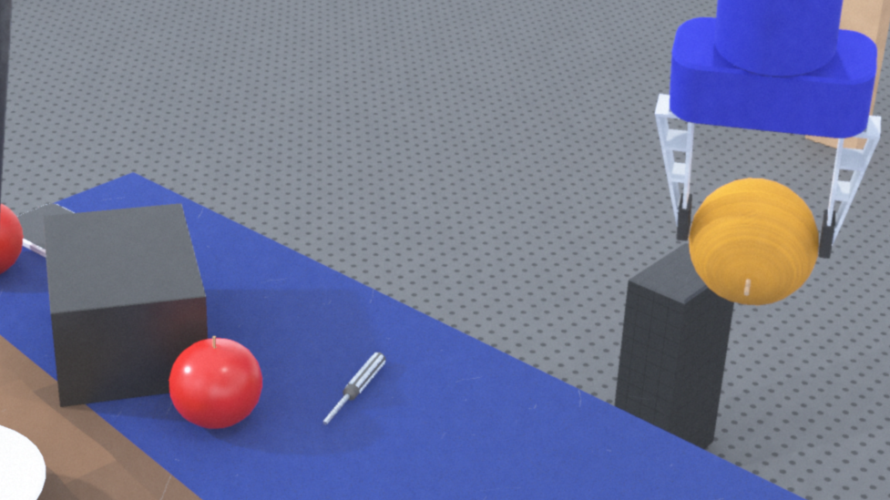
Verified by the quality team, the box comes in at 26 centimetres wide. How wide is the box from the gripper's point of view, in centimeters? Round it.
26 centimetres
